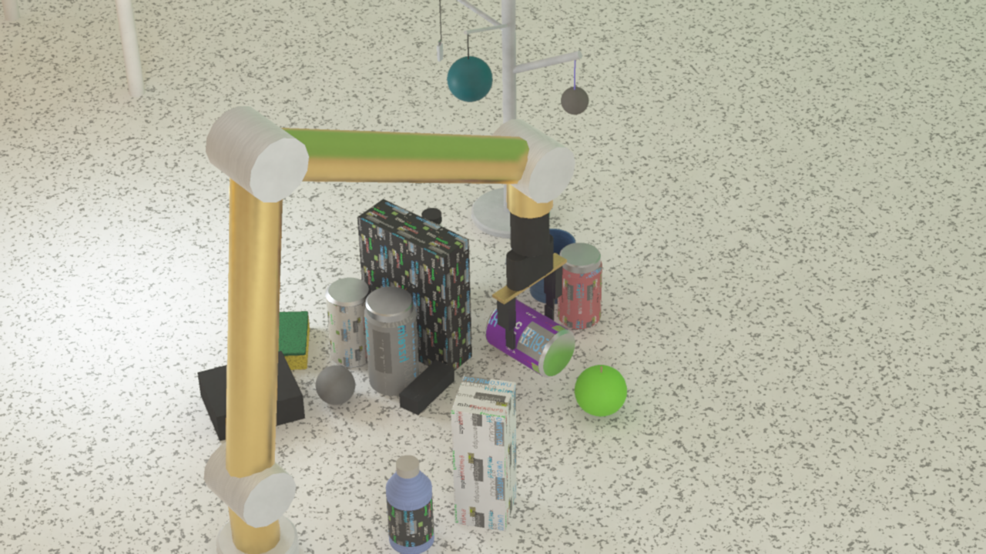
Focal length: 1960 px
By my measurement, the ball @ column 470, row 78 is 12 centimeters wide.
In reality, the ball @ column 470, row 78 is 12 centimeters wide.
